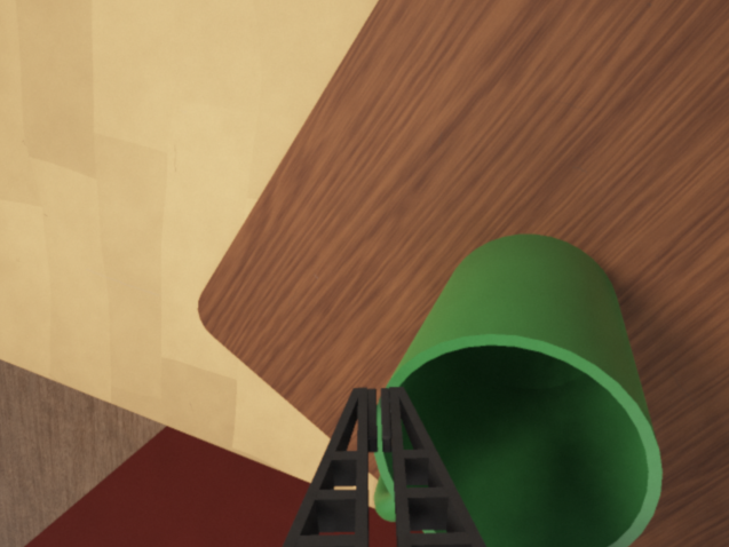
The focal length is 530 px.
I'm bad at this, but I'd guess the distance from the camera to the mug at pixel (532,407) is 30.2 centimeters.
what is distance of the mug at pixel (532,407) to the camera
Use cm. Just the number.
22.9
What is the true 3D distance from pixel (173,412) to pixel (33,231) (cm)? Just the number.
14.3
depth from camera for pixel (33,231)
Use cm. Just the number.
33
